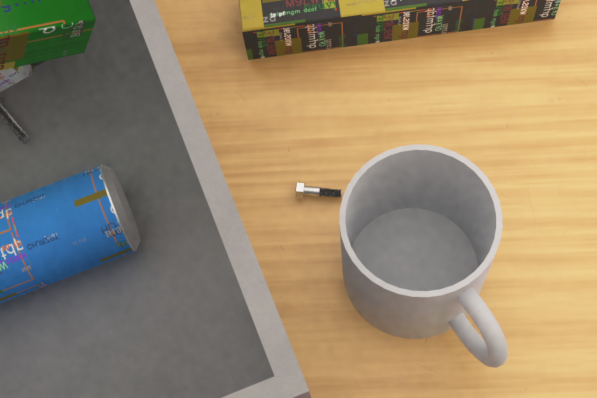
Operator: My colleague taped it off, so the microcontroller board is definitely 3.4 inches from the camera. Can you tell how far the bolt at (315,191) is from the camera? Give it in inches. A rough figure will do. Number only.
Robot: 23
